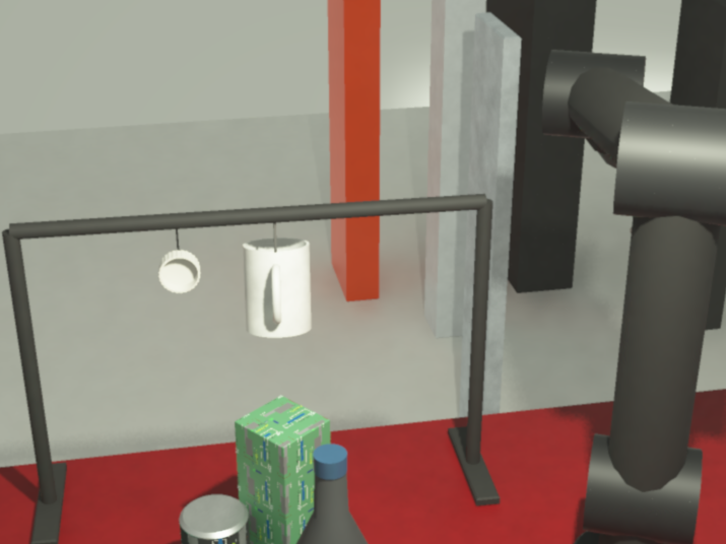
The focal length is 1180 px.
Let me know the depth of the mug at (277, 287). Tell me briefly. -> Looks like 132.4 cm.
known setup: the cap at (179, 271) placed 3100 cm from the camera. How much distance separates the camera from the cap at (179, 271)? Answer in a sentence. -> 3100 cm can't be right. It looks like about 133.9 cm.
